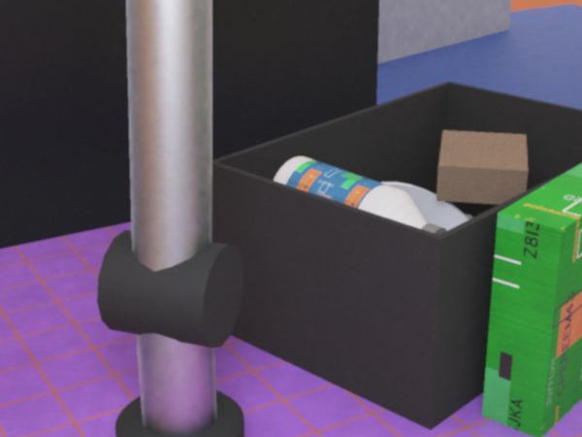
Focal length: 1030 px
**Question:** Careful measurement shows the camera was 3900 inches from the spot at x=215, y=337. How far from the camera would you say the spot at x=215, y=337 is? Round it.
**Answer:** 3900 inches can't be right. It looks like about 29 inches.

